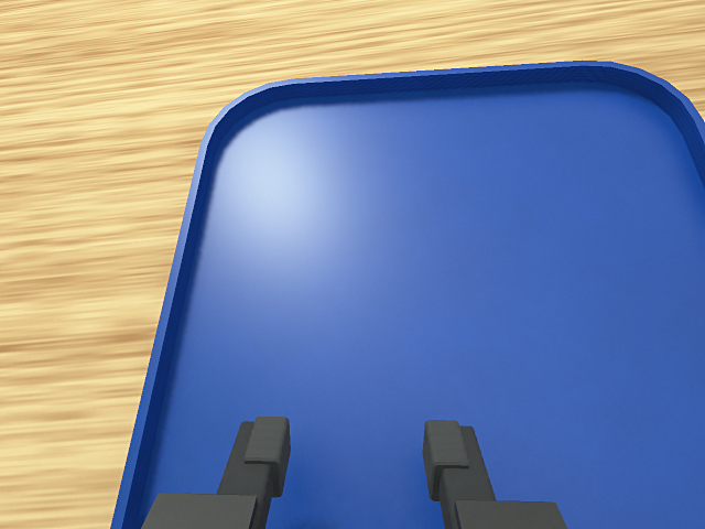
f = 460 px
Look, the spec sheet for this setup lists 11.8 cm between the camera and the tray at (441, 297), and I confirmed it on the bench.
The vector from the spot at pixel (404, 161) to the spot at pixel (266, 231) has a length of 4.7 cm.
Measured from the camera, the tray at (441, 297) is 11.8 cm away.
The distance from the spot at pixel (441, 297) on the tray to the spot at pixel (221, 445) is 6.3 cm.
